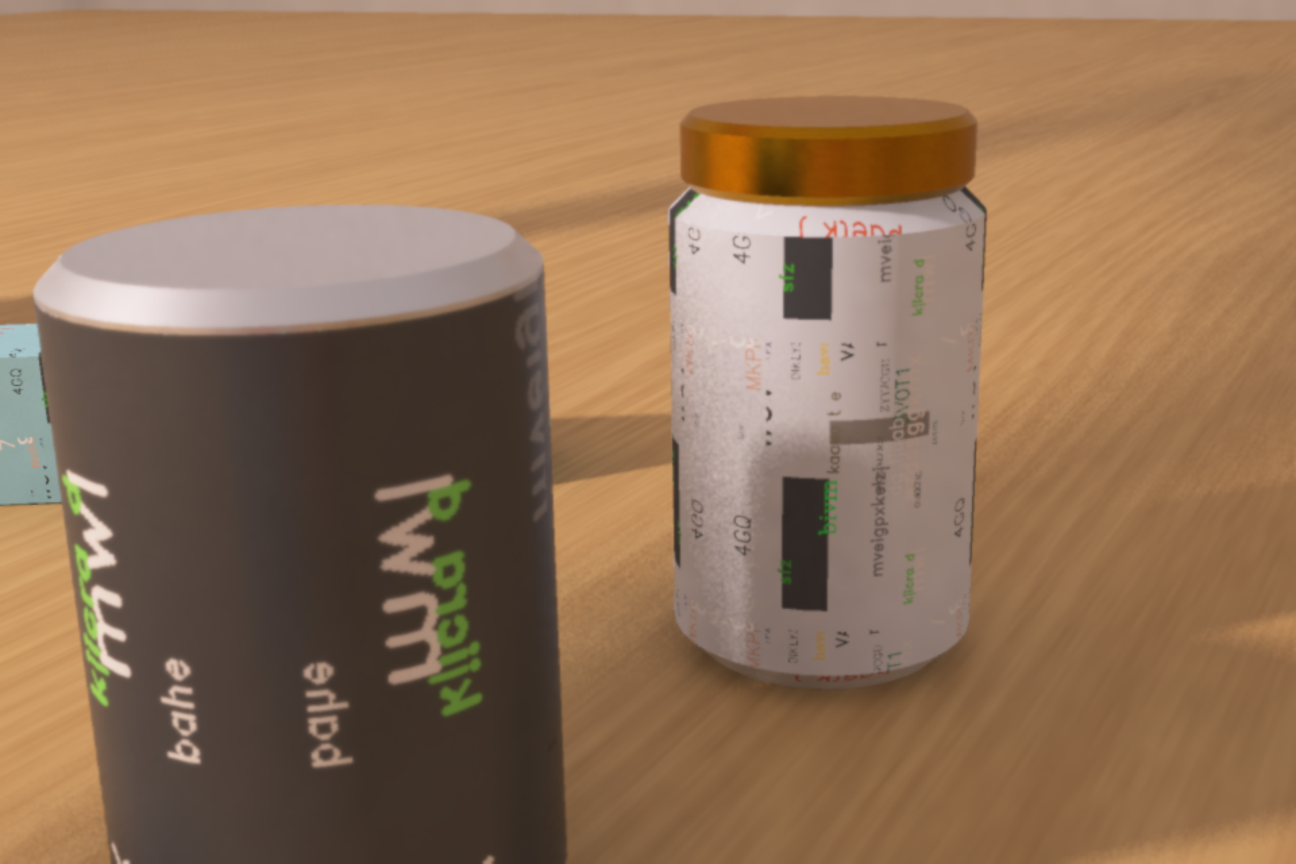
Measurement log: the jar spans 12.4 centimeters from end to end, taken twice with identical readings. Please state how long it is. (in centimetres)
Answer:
12.4cm
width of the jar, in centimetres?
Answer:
Around 6.3cm
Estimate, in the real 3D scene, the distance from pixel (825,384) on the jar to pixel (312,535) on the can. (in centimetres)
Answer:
Around 12.8cm
